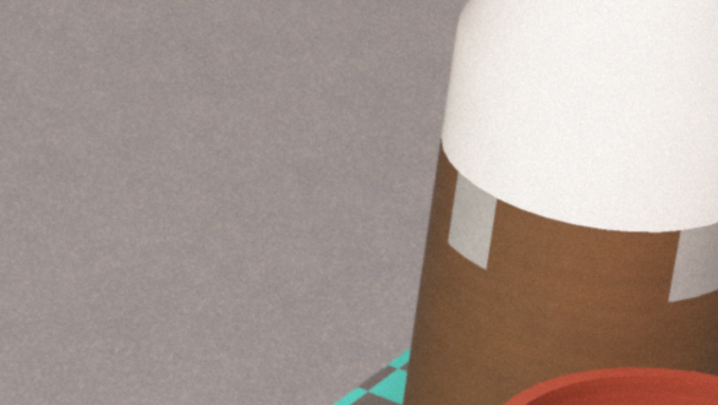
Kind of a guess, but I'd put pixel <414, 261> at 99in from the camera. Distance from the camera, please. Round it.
Approximately 117in

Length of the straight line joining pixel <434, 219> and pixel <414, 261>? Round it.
Approximately 88in

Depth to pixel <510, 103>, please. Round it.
Approximately 27in

